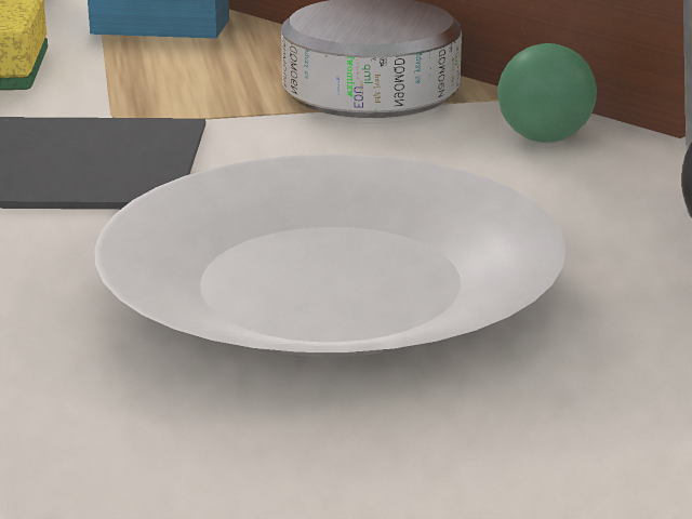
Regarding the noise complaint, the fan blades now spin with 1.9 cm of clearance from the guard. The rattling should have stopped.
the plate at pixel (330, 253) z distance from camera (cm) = 56.8
